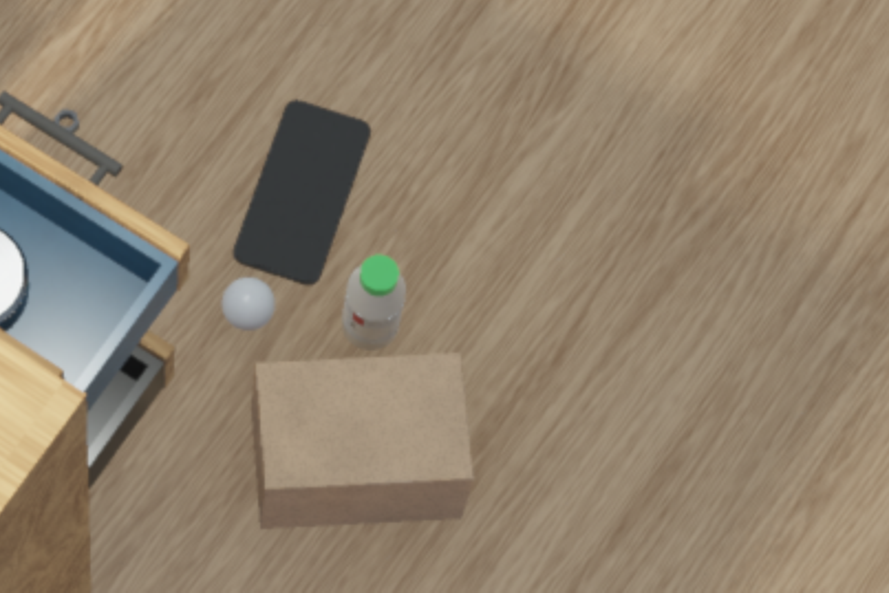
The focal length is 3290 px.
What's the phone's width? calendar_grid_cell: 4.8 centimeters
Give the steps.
Depth ~ 270.6 cm
Opposite edges: (258, 176), (343, 206)
Span in the image = sqrt((343 - 258)**2 + (206 - 176)**2) = 90 px
Physical span = depth * span in the image / focal length = 270.6 * 90 / 3290 = 7.4 cm
